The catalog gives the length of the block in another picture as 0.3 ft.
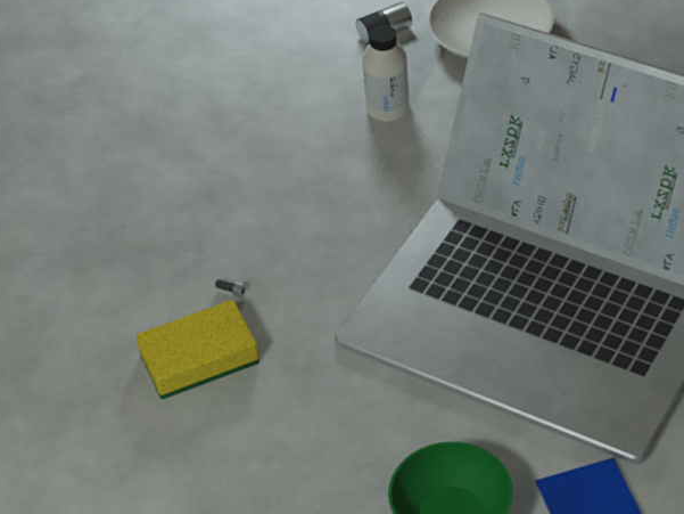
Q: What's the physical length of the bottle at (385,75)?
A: 0.4 ft
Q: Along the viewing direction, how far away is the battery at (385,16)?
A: 6.6 ft
